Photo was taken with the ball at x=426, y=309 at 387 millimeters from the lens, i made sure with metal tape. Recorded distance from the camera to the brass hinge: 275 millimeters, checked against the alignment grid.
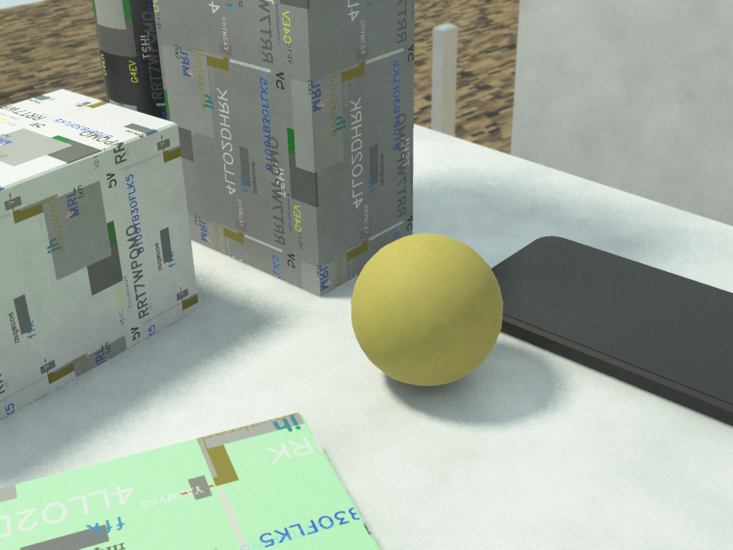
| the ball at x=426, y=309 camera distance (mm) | 387 |
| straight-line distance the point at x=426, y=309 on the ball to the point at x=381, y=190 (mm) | 135 |
